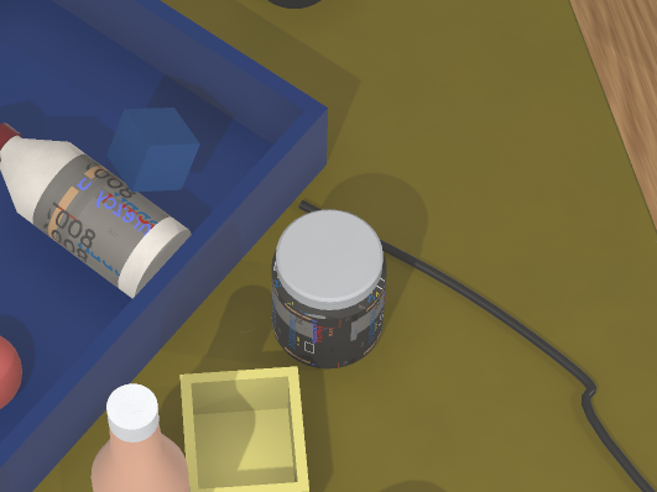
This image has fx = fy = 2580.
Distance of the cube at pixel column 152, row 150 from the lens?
1.75 m

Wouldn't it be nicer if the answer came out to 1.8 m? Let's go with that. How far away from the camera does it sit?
1.75 m

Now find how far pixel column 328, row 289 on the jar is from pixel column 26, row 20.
0.37 m

